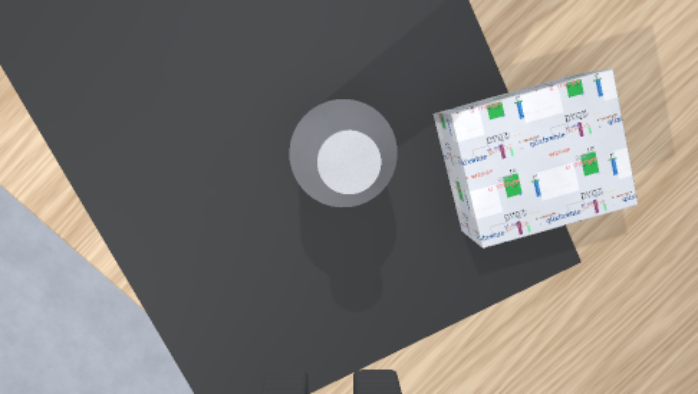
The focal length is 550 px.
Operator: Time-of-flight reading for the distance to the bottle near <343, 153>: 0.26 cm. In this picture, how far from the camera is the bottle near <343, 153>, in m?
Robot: About 0.256 metres, going by the photo. Is 0.26 cm a typo?
